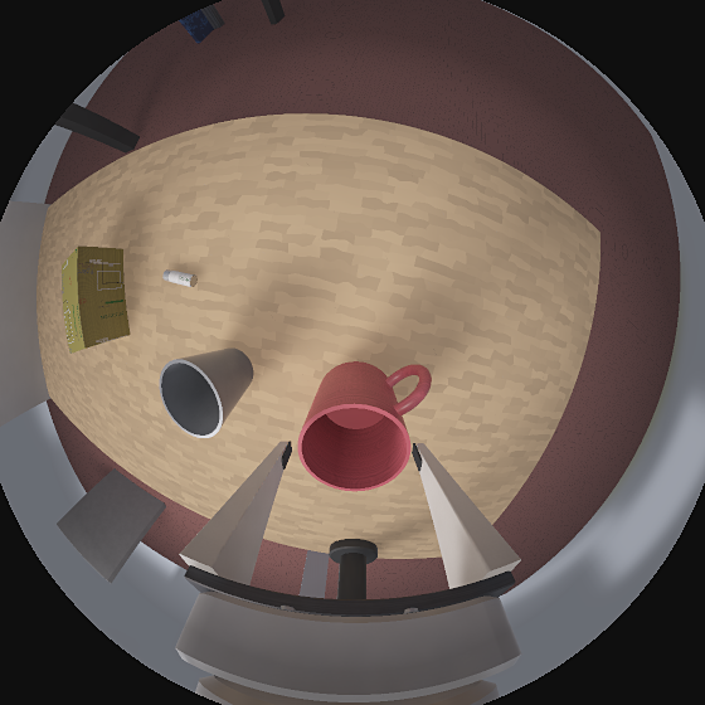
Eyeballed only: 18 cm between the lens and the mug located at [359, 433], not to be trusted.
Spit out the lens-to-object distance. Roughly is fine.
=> 24 cm
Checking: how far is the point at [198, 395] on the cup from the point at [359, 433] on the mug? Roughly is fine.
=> 18 cm
